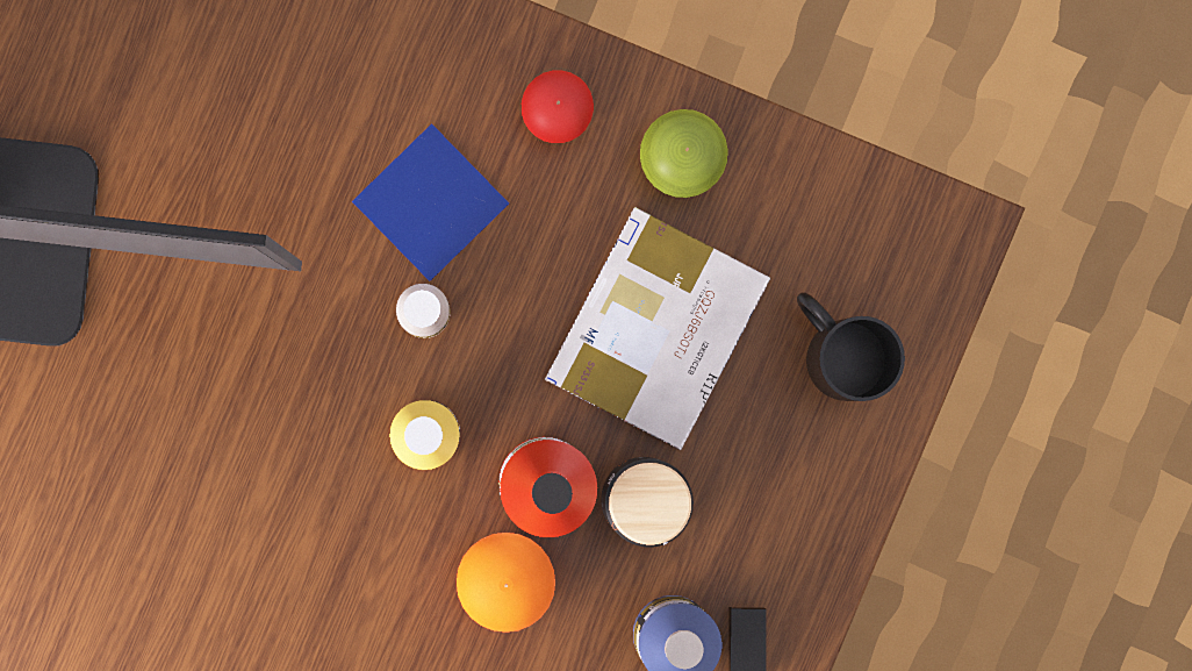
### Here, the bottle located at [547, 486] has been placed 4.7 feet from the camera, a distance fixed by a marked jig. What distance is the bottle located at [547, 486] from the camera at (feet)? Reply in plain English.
The stated value is 4.7 feet.

